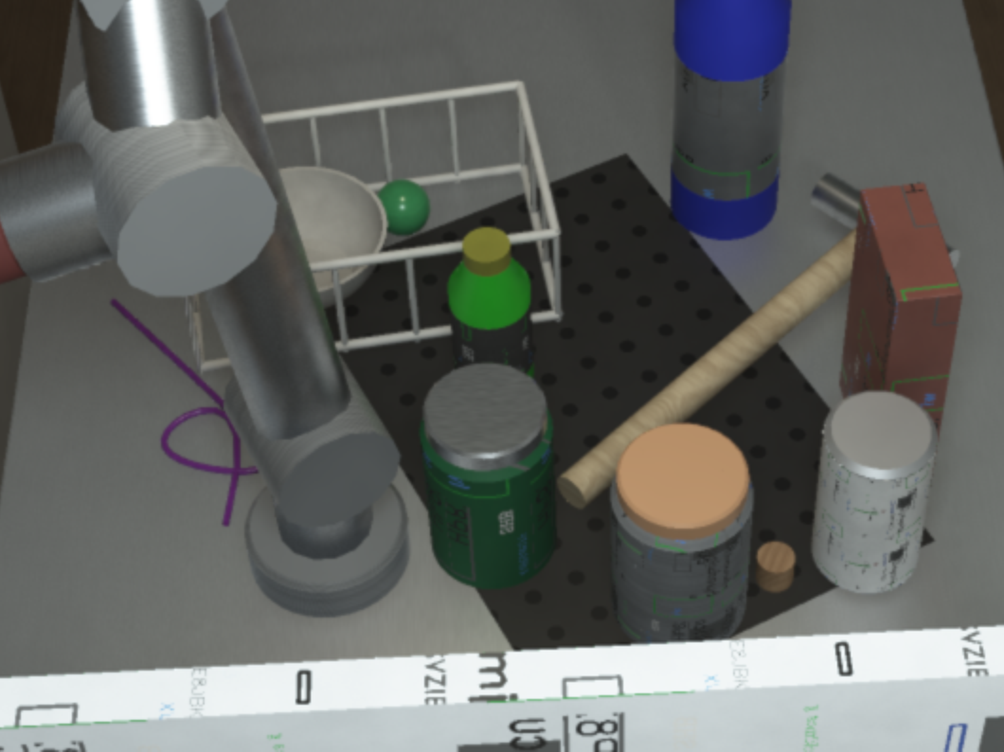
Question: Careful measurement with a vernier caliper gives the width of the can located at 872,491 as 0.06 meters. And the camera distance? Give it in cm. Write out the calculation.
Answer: True size ≈ 6.0 cm, as given
Opposite edges: (819, 483), (927, 500)
Apparent size = √((927 − 819)² + (500 − 483)²) = 109 px
Focal length ≈ 2270 px
Distance = focal length × true size / apparent size = 2270 × 6.0 / 109 = 125.0 cm
